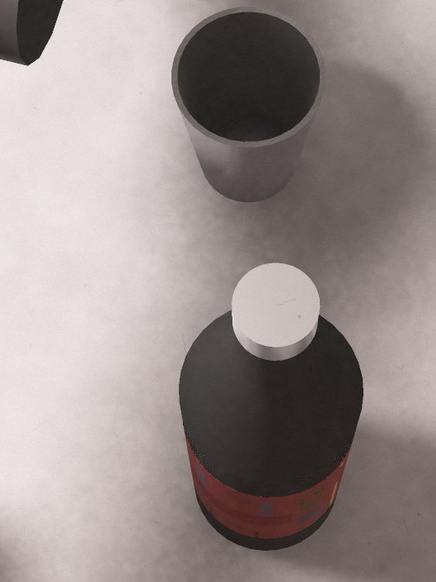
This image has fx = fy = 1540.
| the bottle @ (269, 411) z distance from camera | 58.6 centimeters. |
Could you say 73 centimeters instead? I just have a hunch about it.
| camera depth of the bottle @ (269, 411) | 58.6 centimeters. |
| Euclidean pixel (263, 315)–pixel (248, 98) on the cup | 35.1 centimeters. |
